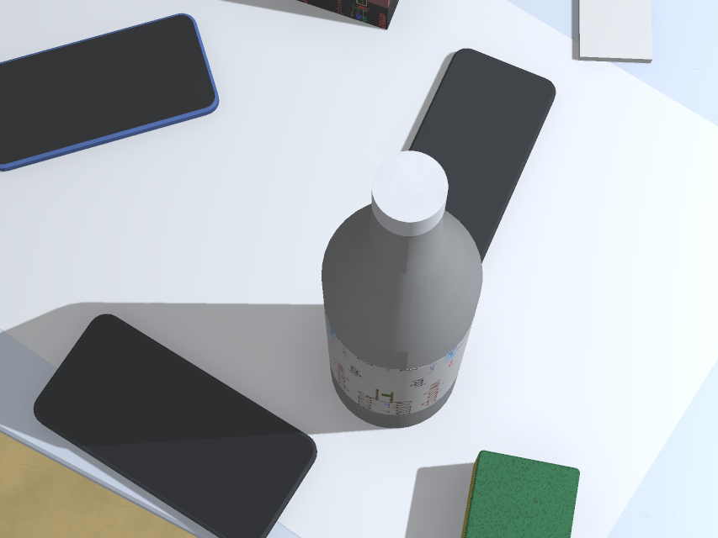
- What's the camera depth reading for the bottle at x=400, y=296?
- 61 cm
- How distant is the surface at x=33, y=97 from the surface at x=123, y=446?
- 23 cm
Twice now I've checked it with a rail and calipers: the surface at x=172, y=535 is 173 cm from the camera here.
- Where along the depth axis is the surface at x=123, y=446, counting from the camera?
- 81 cm
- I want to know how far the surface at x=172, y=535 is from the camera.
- 173 cm
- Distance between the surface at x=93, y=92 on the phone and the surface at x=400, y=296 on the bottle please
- 35 cm
